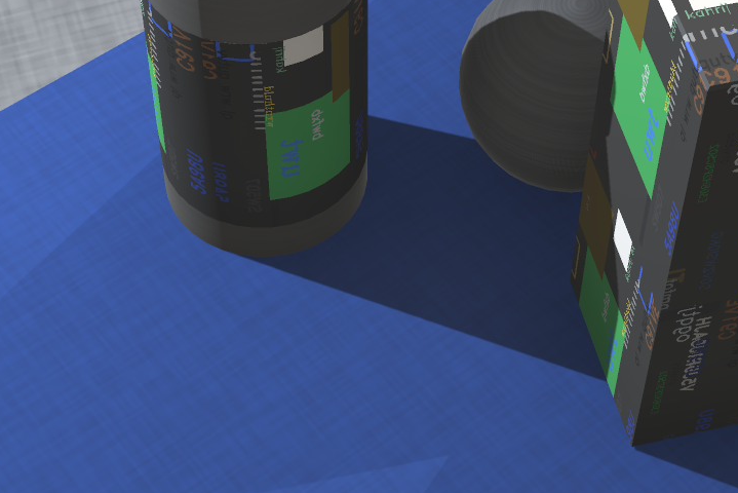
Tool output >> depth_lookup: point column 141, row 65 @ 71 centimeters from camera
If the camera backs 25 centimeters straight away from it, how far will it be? 96 centimeters
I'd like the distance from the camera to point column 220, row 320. 64.7 centimeters
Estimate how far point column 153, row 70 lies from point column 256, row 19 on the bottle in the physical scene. 6.1 centimeters
